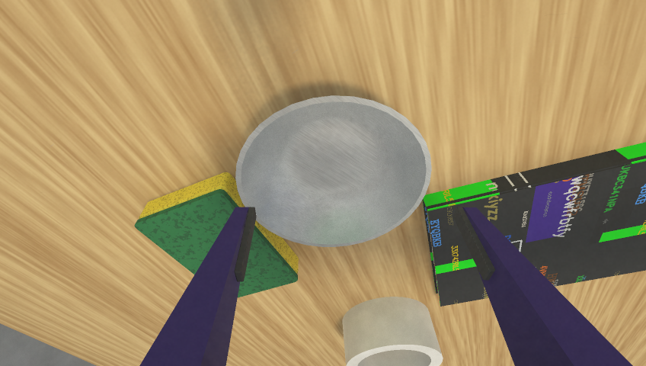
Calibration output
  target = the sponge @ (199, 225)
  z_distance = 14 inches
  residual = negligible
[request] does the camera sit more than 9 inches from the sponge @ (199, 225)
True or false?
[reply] True.
